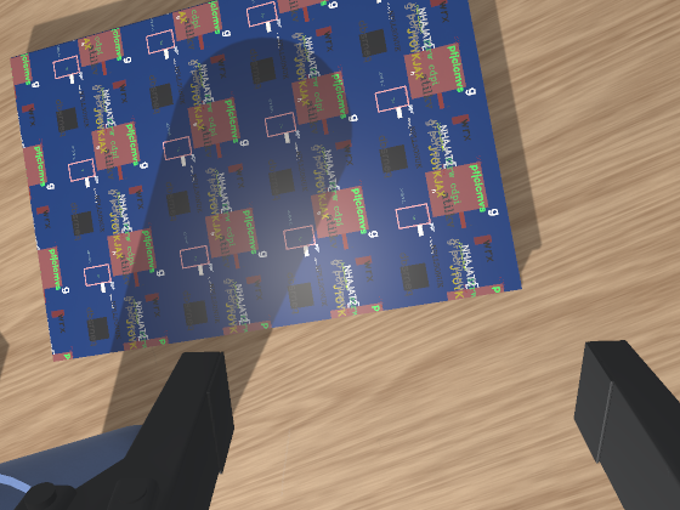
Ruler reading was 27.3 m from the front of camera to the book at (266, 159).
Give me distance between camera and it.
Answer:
About 27.3 centimetres, going by the photo. Is 27.3 m a typo?
